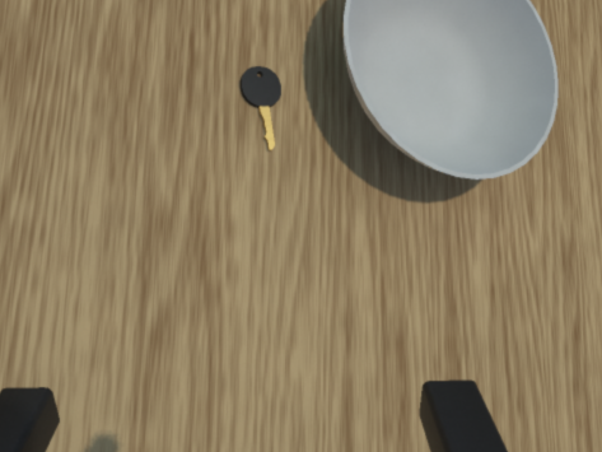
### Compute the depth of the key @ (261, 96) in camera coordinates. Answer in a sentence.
Seen from the camera, the key @ (261, 96) lies at a depth of 35.5 cm.

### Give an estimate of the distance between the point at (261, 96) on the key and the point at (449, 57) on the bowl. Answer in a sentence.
In the real scene, the point at (261, 96) on the key and the point at (449, 57) on the bowl are separated by 15.5 cm, point to point.

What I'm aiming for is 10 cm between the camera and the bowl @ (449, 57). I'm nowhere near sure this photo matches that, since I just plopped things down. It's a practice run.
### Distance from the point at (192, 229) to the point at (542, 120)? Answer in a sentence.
Measured point to point, the point at (542, 120) and the point at (192, 229) are 24.9 cm apart.

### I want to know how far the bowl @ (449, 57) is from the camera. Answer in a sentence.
The distance between the lens and the bowl @ (449, 57) is 42.3 cm.

